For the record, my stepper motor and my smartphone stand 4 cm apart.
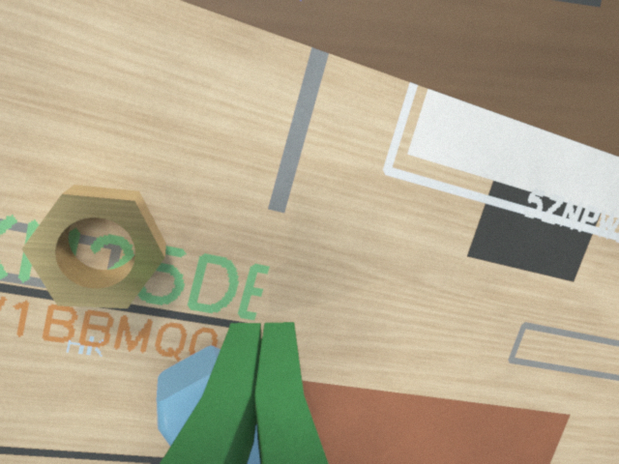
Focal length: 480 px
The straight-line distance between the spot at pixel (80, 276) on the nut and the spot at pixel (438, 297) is 10.1 cm.
